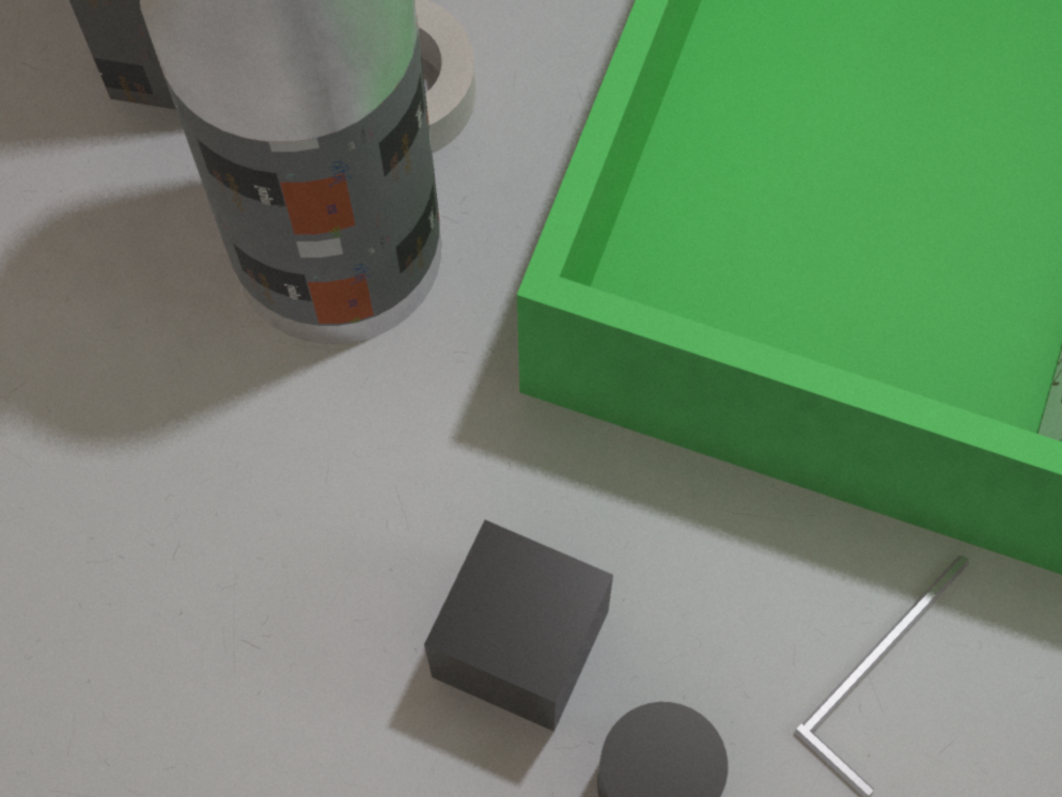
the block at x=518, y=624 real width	1.7 in.
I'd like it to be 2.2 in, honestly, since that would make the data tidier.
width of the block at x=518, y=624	1.7 in.
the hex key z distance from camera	22.2 in.
